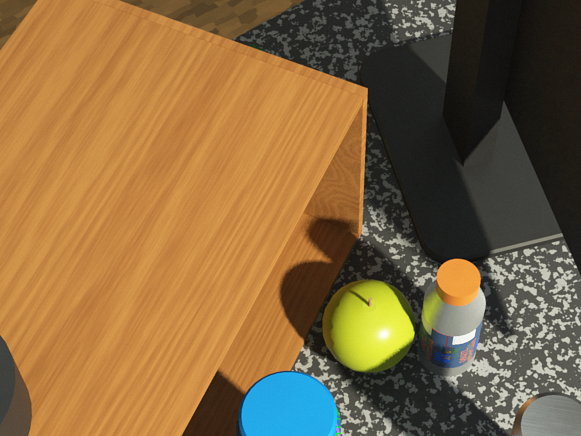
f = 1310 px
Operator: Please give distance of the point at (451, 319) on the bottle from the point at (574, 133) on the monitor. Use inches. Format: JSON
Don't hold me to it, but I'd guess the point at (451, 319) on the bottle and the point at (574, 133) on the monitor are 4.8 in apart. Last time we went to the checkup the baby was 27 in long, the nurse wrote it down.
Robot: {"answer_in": 6}
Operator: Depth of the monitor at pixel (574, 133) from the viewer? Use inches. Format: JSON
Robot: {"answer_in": 34.4}
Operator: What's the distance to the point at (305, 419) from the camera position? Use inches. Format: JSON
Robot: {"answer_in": 31.8}
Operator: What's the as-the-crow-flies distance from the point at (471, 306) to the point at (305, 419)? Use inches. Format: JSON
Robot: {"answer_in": 6.6}
